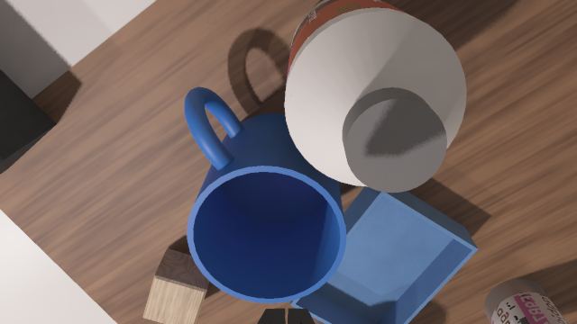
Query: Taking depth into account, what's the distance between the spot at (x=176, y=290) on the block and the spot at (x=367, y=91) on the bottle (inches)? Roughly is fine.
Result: 8
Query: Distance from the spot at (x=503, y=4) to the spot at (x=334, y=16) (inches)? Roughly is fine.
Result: 5
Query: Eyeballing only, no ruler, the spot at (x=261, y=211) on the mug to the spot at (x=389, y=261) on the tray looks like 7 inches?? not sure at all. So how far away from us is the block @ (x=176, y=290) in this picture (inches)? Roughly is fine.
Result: 12
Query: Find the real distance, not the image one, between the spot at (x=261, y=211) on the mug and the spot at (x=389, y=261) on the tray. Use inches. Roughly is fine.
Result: 4
